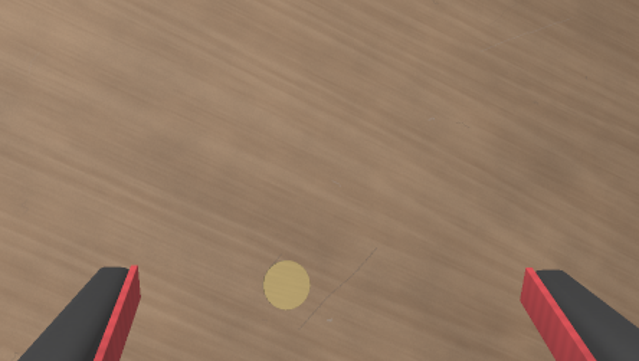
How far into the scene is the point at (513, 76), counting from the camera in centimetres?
35.1
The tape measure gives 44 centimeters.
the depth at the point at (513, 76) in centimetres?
44
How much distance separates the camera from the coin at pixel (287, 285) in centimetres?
38
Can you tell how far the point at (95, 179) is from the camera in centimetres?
35.3
